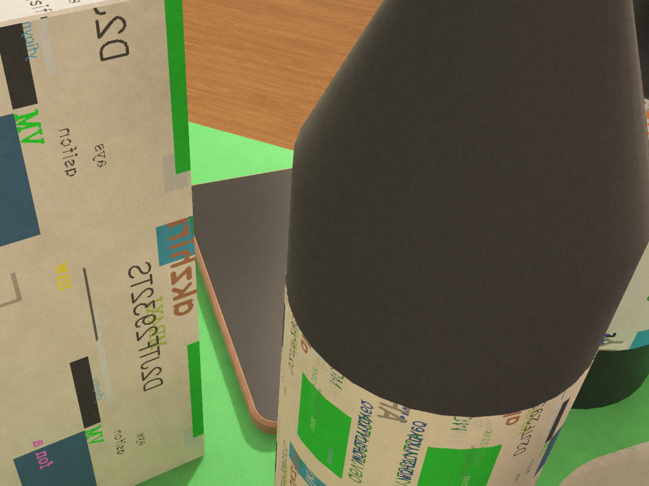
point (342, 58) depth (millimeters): 2034
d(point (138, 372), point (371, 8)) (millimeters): 2060
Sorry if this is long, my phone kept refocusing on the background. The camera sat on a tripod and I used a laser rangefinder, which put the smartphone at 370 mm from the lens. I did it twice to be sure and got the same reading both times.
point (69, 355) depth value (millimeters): 257
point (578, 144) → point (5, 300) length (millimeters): 159
